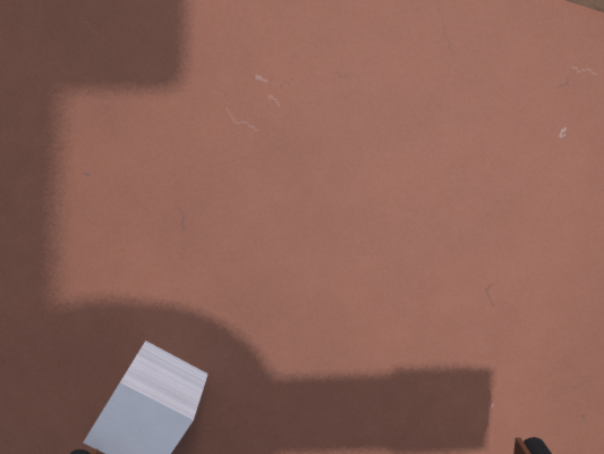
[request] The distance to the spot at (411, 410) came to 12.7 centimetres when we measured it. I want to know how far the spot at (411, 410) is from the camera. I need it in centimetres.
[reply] The depth is 12.7 centimetres.
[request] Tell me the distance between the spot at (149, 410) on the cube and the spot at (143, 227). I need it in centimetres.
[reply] It comes to 4.1 centimetres.
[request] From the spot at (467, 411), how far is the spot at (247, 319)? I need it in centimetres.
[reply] Straight line: 6.5 centimetres.
